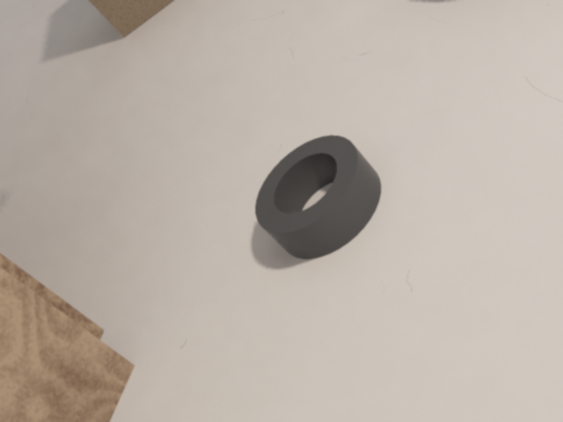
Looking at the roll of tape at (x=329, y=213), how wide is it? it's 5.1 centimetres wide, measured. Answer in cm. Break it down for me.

Real span ≈ 5.1 cm (given)
No estimate is needed, so the answer is 5.1 cm.
